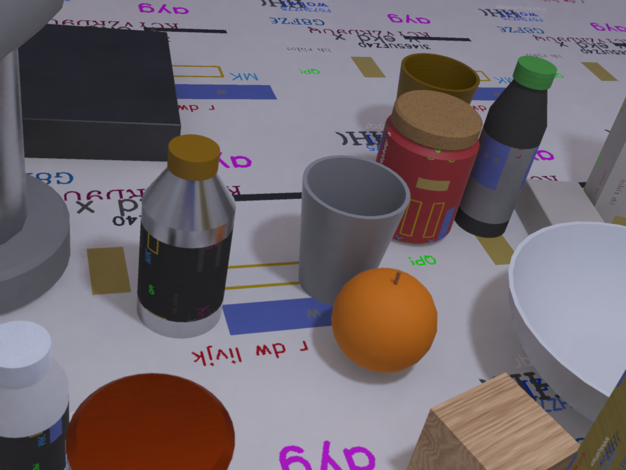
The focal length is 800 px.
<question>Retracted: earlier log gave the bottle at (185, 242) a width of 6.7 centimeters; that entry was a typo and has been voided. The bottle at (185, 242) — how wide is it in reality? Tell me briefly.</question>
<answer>Somewhere near 5.6 centimeters.</answer>
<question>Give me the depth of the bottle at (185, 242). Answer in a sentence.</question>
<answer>The camera is 47.2 centimeters from the bottle at (185, 242).</answer>
